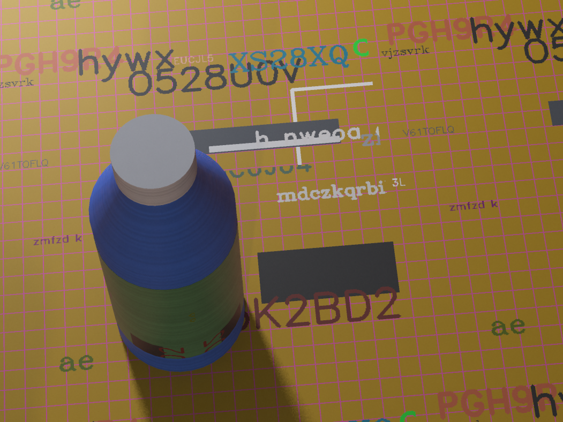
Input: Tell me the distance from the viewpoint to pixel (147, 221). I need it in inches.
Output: Approx. 22.9 inches
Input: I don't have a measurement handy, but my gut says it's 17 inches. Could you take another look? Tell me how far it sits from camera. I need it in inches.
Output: Approx. 22.9 inches
